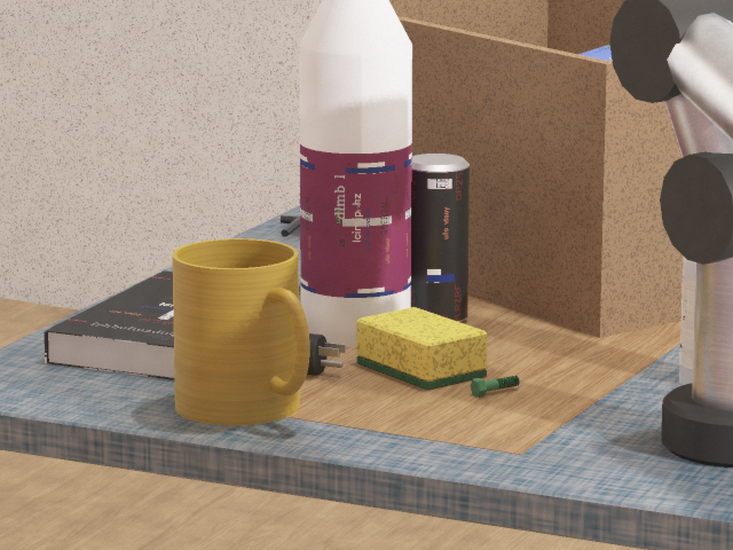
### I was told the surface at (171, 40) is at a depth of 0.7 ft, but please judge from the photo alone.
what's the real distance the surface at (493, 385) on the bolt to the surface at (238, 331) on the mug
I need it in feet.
0.7

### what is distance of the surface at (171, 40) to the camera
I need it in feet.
16.4

